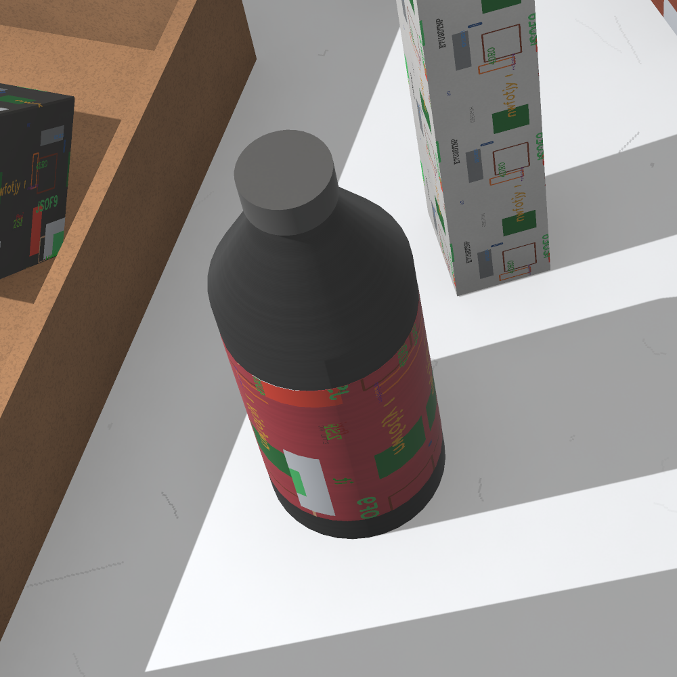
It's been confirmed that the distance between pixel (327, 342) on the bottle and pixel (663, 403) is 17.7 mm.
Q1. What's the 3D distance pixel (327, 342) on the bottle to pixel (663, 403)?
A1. 17.7 mm can't be right. It looks like about 17.7 cm.

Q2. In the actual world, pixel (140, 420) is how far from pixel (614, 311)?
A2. 19 cm

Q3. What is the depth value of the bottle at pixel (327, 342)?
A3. 57.3 cm

